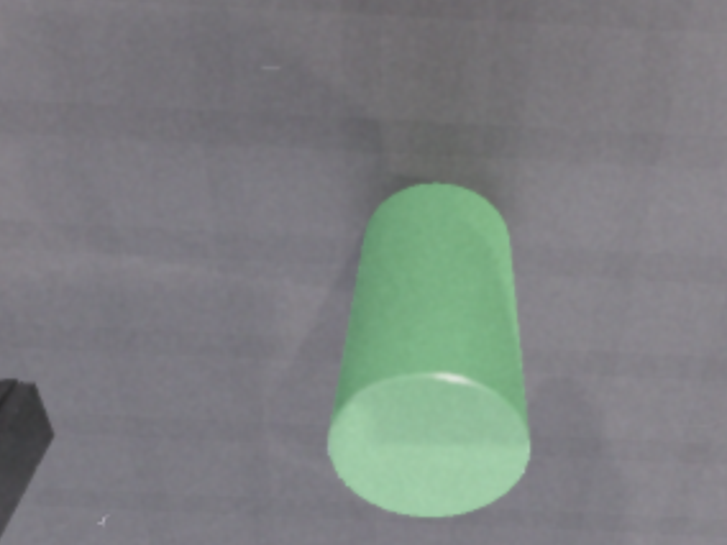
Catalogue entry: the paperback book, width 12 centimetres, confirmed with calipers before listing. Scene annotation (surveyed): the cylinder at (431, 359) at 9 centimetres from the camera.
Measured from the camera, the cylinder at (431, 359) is 9 centimetres away.
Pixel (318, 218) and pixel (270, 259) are 1 centimetre apart.
